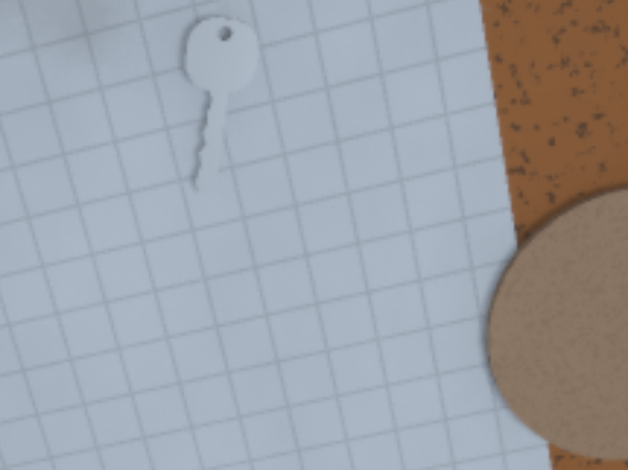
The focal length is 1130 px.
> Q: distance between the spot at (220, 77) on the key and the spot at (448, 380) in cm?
roughly 12.1 centimetres
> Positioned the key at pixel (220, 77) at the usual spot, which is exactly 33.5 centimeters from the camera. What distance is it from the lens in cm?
33.5 centimetres
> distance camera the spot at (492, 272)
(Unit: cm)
roughly 36.1 centimetres
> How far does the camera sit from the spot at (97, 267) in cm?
roughly 34.9 centimetres
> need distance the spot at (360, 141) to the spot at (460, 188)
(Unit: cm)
roughly 3.3 centimetres
